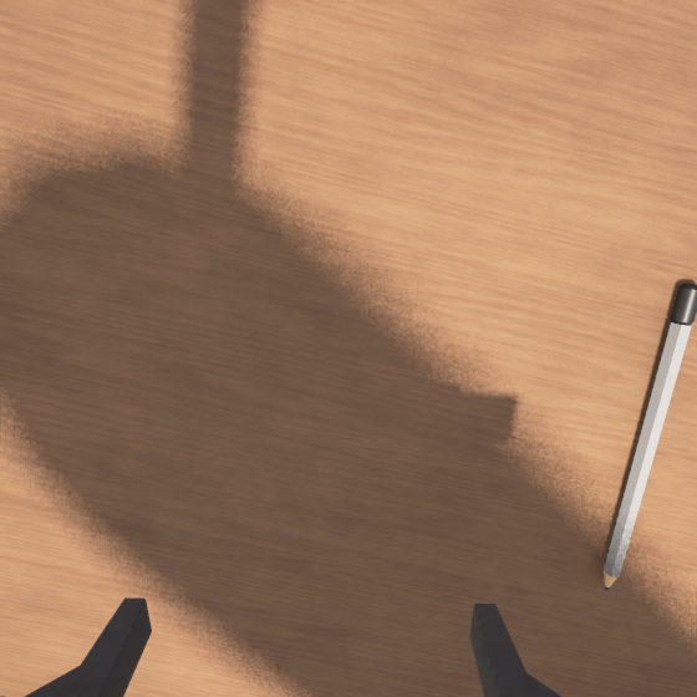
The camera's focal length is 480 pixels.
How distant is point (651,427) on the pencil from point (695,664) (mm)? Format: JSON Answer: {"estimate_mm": 139}
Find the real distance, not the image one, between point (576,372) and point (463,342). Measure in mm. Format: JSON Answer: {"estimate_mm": 45}
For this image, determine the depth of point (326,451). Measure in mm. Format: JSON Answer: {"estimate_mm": 196}
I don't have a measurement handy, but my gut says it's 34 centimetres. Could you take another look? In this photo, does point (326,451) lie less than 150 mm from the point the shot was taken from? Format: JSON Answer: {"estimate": false}
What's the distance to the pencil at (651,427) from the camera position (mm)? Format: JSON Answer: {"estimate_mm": 181}
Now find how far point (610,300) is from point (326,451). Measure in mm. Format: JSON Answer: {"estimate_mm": 120}
